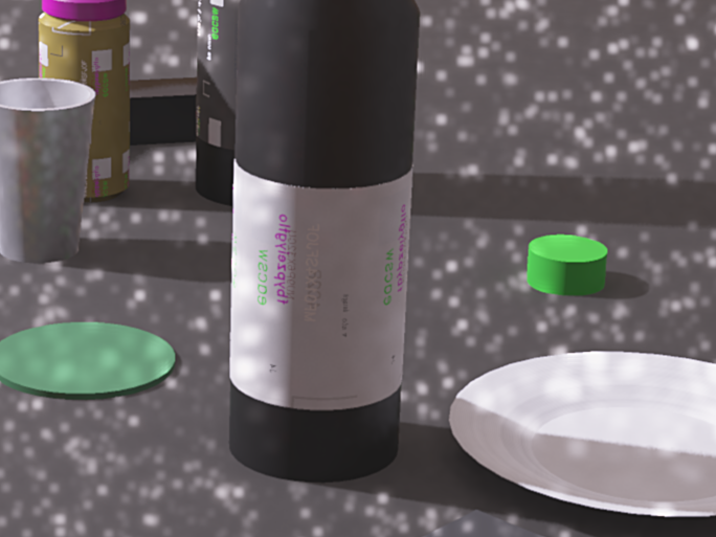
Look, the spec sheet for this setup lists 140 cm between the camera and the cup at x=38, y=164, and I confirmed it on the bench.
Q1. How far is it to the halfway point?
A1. 70 cm

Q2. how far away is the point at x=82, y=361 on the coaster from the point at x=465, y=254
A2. 30.9 cm

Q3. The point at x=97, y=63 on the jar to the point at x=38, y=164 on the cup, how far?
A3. 13 cm

